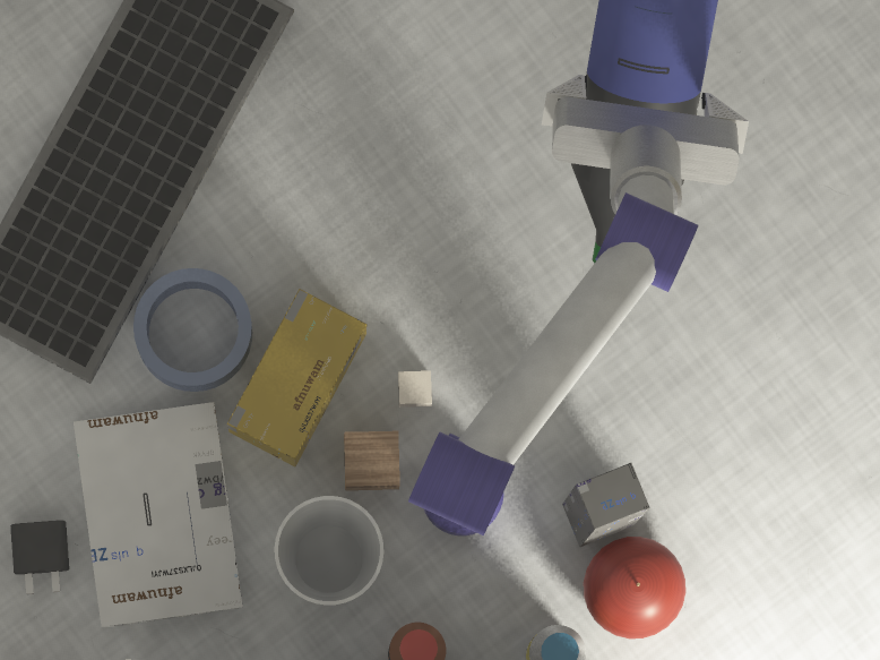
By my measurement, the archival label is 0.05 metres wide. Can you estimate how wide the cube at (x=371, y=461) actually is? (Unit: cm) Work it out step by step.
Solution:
Distance from the camera ≈ 358.6 cm
Opposite edges: (345, 461), (398, 460)
Size in pixels = √((398 − 345)² + (461 − 460)²) = 53 px
Focal length ≈ 4350 px
Physical size = distance from the camera × size in pixels ÷ focal length = 358.6 × 53 ÷ 4350 = 4.4 cm
